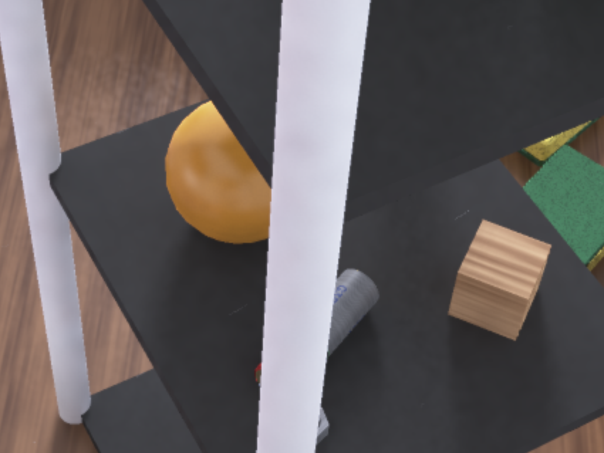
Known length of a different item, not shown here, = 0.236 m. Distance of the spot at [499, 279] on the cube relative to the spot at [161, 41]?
0.543 m
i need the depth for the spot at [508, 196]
0.734 m
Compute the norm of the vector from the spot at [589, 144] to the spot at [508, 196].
0.379 m
